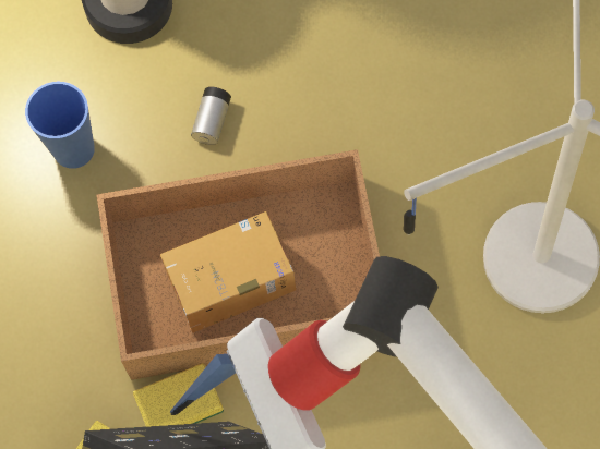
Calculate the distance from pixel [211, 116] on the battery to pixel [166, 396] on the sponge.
Going straight from pixel [211, 116] on the battery to pixel [166, 396] on the sponge covers 1.1ft.
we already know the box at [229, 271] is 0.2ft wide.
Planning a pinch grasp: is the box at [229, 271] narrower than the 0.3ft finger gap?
yes
